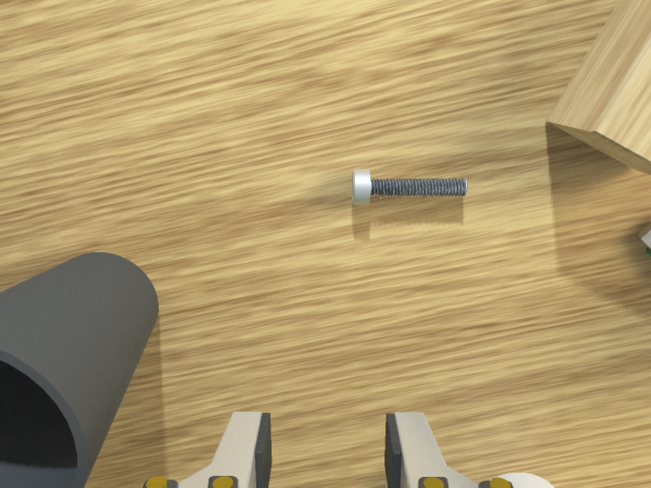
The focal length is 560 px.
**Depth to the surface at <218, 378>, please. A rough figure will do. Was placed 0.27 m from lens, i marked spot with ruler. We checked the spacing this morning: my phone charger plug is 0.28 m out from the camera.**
0.27 m

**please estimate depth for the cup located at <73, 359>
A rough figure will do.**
0.17 m

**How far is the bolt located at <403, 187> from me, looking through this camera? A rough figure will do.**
0.23 m

